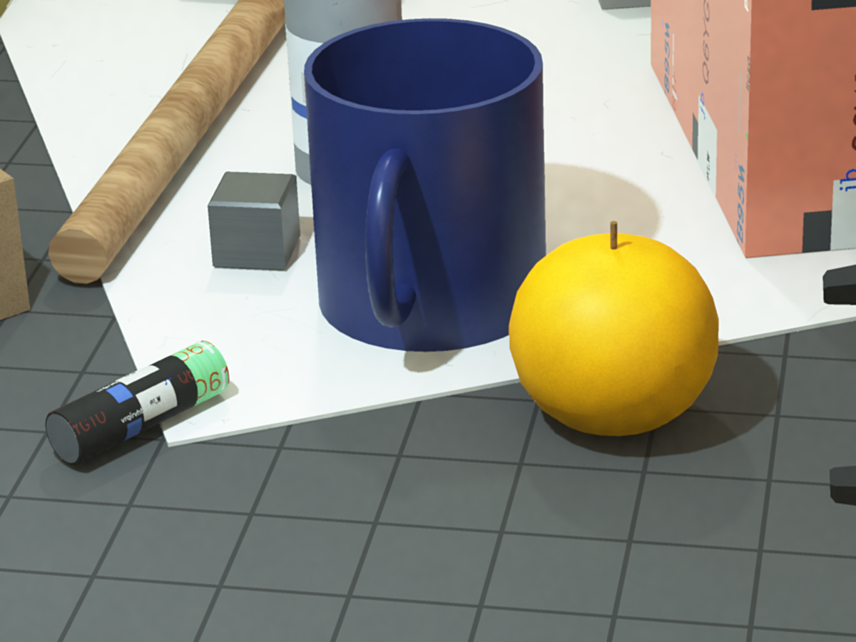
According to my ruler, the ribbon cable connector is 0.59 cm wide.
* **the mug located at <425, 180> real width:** 9 cm
